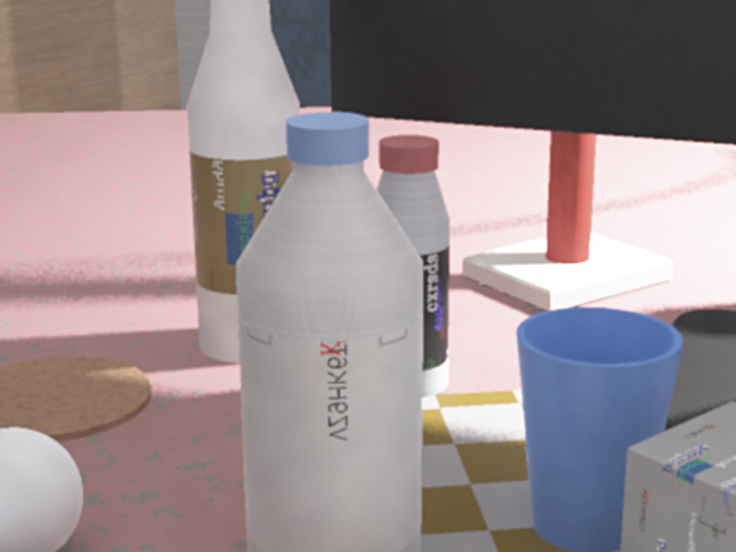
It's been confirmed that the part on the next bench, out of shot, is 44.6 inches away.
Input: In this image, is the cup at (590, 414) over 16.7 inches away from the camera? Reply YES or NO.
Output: YES
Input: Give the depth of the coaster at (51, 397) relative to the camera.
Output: about 26.7 inches
